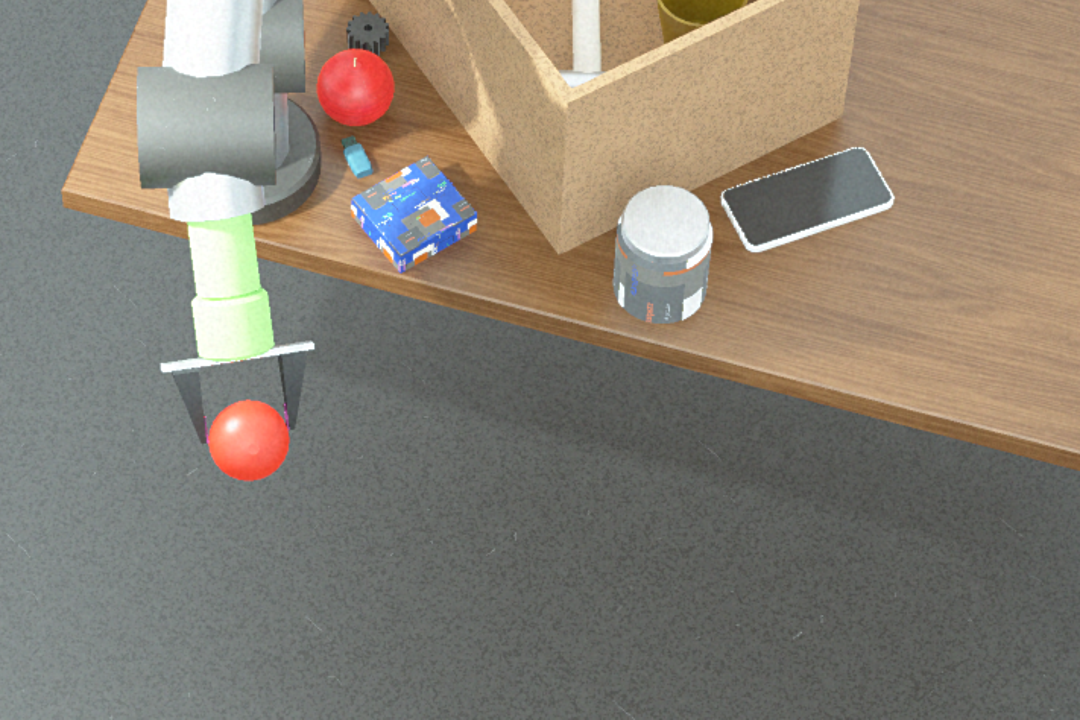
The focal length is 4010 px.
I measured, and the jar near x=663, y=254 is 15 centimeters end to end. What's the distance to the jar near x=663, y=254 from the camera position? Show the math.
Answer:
True span = 15.0 cm (as stated)
Edge pixels: (656, 323), (669, 185)
Apparent span = √((669 − 656)² + (323 − 185)²) = 139 px
Depth = focal length × true span ÷ apparent span = 4010 × 15.0 ÷ 139 = 432.7 cm
